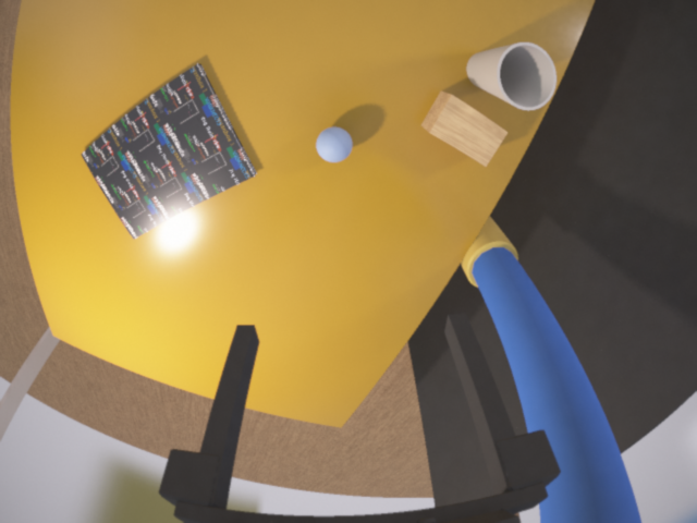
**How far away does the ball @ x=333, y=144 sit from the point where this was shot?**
35.5 cm

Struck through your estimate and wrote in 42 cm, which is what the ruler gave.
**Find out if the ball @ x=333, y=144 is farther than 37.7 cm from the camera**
yes

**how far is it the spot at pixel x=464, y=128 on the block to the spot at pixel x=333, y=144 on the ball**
17.9 cm

